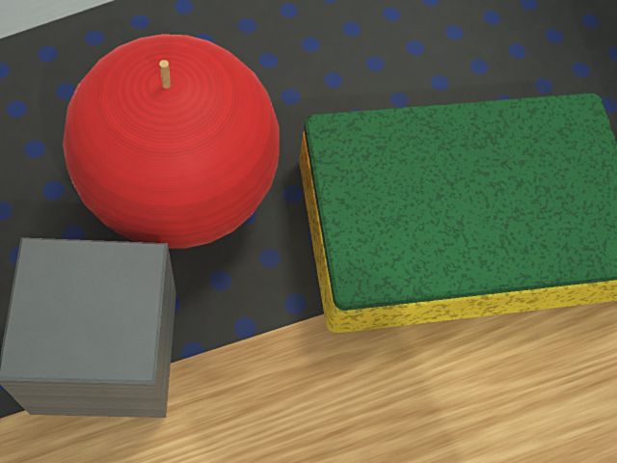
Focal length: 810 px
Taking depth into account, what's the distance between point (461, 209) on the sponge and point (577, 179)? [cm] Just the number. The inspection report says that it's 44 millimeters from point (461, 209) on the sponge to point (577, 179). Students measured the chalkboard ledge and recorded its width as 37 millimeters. 4.4
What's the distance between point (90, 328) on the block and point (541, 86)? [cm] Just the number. 20.8
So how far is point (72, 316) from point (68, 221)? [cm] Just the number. 6.9
